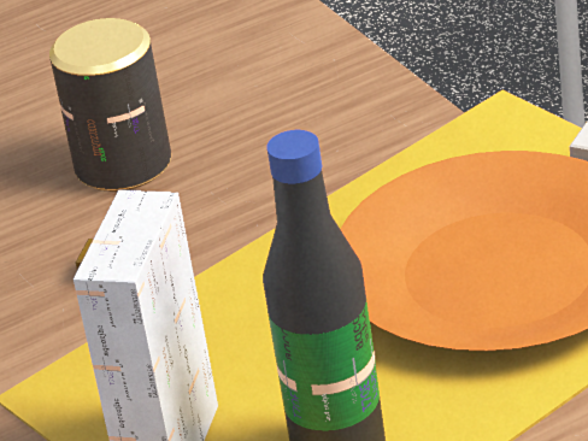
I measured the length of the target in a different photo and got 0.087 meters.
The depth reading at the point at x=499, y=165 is 1.7 meters.
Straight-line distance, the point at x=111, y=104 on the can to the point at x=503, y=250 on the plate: 0.3 meters.
